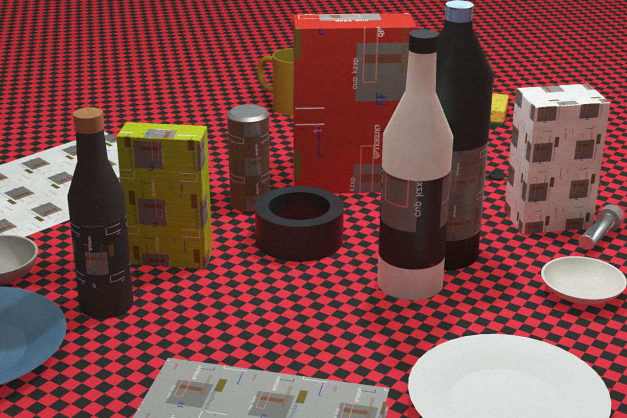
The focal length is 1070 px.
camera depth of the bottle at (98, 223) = 112.2 centimeters
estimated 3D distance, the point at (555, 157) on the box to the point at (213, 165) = 49.2 centimeters
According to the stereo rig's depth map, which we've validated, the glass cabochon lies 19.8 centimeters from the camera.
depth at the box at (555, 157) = 131 centimeters
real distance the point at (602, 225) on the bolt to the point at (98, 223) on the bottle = 61.7 centimeters
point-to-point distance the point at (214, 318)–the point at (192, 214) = 13.4 centimeters
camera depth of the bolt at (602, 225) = 132.6 centimeters
